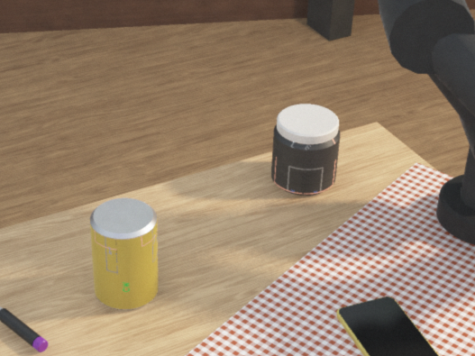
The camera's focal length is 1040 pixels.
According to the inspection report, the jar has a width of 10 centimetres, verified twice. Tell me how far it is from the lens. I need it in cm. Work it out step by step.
Actual span = 10.0 cm (your figure)
Edge pixels: (273, 146), (338, 153)
Apparent span = √((338 − 273)² + (153 − 146)²) = 65 px
Distance = focal length × actual span / apparent span = 1040 × 10.0 / 65 = 160.0 cm
